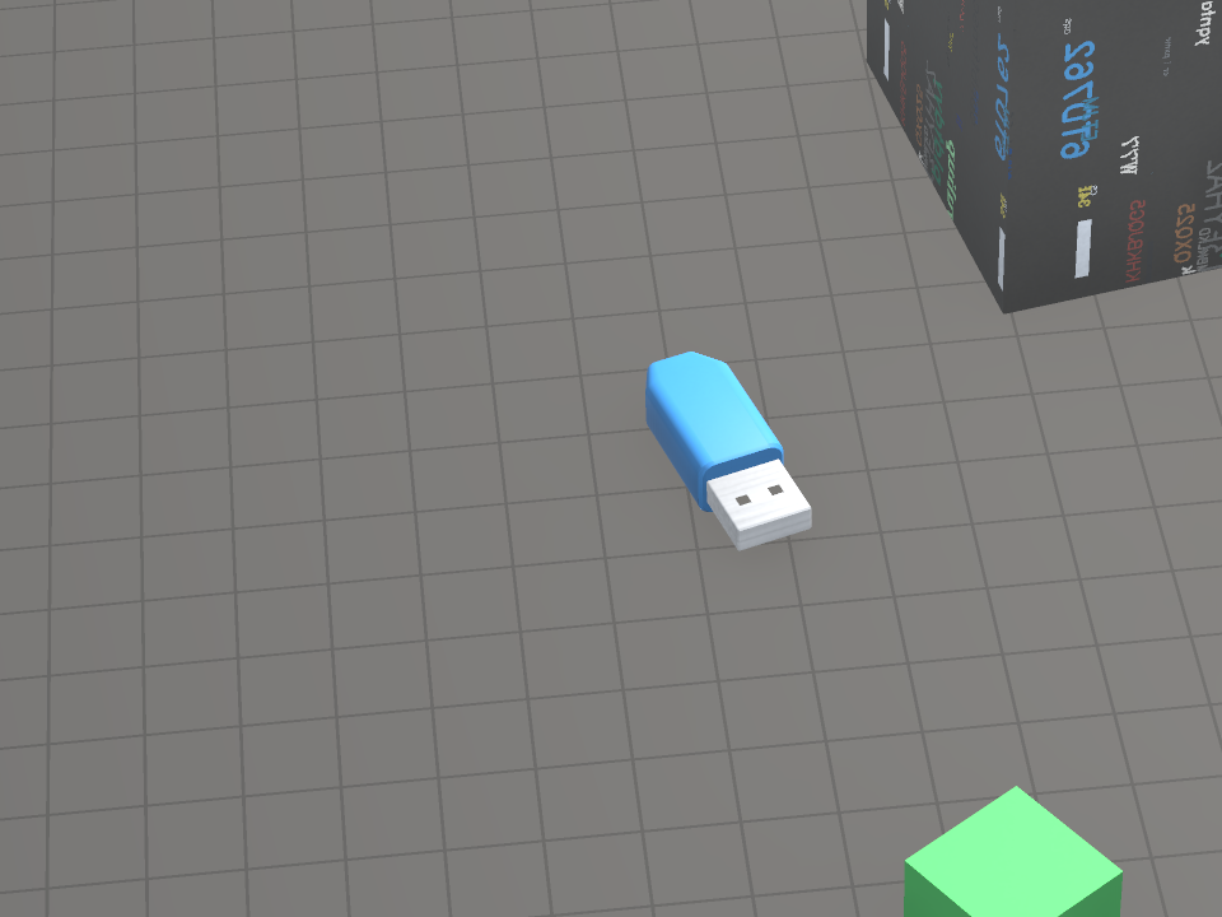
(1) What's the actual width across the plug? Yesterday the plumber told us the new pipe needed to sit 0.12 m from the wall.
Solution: 0.015 m
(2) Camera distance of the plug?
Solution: 0.617 m
